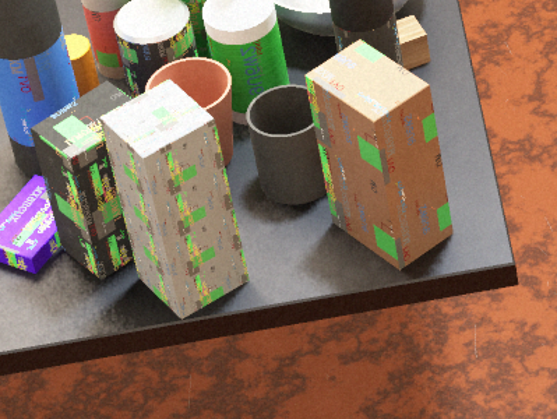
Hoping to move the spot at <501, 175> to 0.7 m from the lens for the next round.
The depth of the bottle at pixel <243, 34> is 3.2 m.
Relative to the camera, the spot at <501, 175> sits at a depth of 4.2 m.
